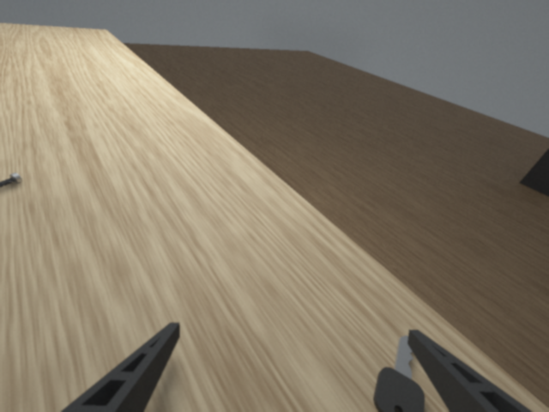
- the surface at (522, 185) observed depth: 196.6 cm
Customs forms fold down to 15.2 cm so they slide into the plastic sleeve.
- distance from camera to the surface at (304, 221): 21 cm
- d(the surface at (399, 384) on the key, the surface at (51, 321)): 16.6 cm
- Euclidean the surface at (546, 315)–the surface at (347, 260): 141.3 cm
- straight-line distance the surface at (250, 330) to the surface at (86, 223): 12.9 cm
